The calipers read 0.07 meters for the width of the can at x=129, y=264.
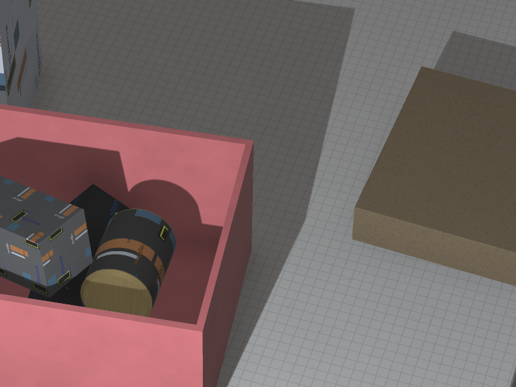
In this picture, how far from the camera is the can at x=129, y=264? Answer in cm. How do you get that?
Real size = 7.0 cm (from the question)
Edge pixels: (96, 251), (164, 277)
Size in pixels = √((164 - 96)² + (277 - 251)²) = 73 px
Focal length ≈ 2090 px
Distance = focal length × real size / size in pixels = 2090 × 7.0 / 73 = 200.4 cm
